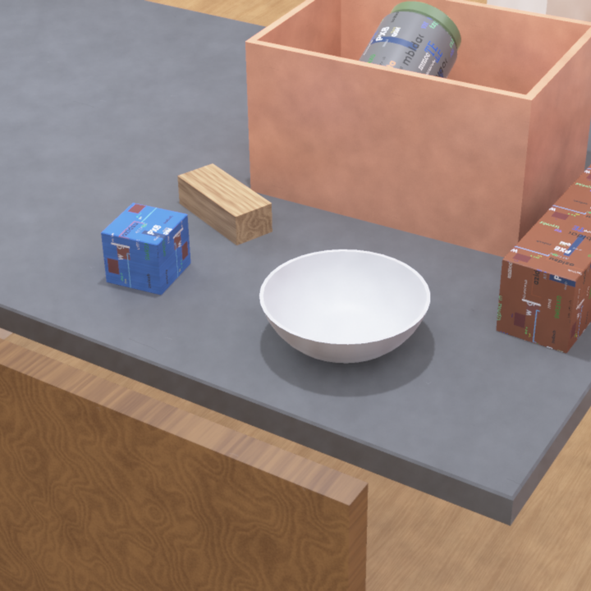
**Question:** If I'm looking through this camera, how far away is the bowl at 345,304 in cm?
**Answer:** 118.6 centimeters.

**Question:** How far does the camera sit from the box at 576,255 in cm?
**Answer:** 111.6 centimeters.

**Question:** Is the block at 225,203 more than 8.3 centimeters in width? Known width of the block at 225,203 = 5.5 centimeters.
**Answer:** No.

